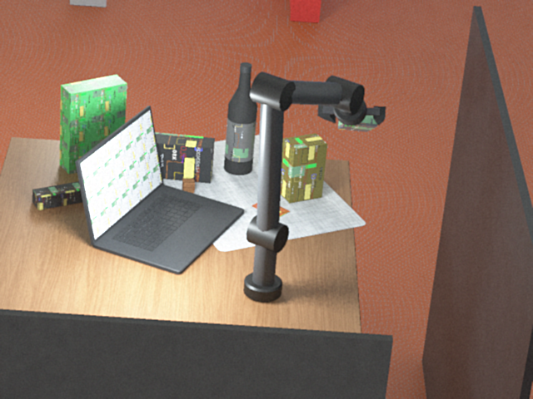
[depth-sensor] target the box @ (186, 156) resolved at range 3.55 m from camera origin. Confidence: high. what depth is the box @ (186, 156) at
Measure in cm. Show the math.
Distance from the camera ≈ 355.0 cm (given)
So the depth is 355.0 cm.
